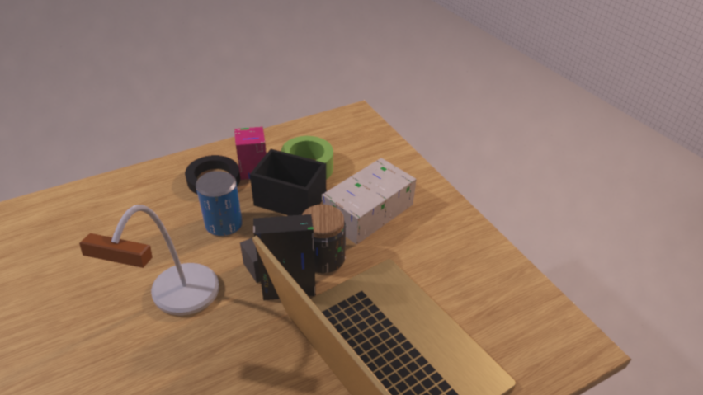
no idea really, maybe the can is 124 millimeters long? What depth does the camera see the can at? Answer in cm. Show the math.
Actual span ≈ 12.3 cm
Endpoints: (213, 172), (226, 235)
Span in pixels = sqrt((226 - 213)^2 + (235 - 172)^2) = 64 px
Focal length ≈ 580 px
Distance from the camera = focal length * actual span / span in pixels = 580 * 12.3 / 64 = 111.5 cm
